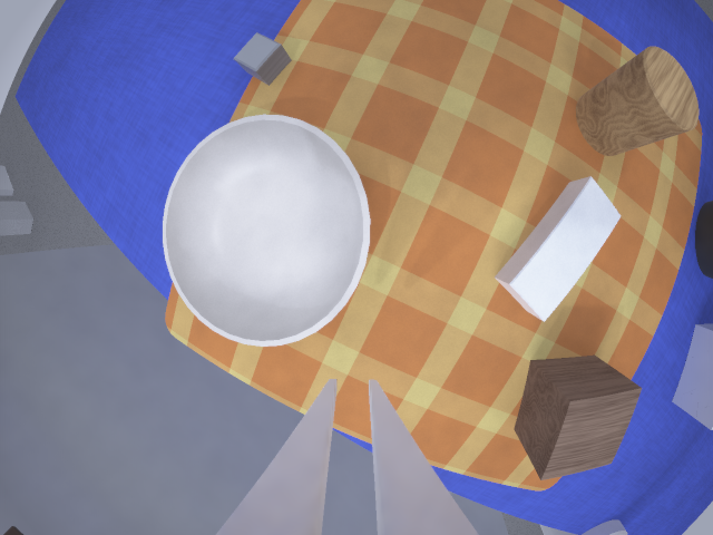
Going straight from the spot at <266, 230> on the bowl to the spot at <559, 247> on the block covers 15.4 centimeters.
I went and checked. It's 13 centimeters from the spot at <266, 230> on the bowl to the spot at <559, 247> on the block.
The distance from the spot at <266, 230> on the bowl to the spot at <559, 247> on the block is 13 centimeters.
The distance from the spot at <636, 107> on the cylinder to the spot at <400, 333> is 14.6 centimeters.
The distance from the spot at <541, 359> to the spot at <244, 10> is 26.3 centimeters.
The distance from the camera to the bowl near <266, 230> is 13.8 centimeters.
